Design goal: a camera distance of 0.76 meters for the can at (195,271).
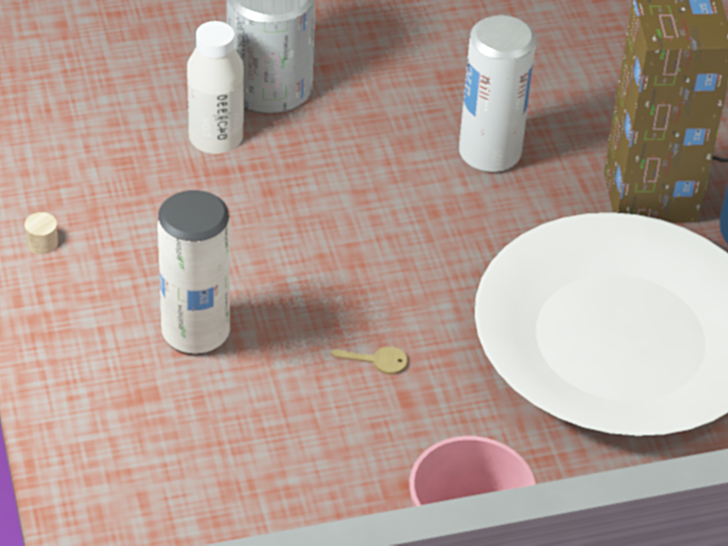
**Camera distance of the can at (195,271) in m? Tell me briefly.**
Estimated at 1.67 meters.

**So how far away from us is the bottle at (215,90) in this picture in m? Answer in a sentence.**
It's roughly 1.84 meters from the lens.

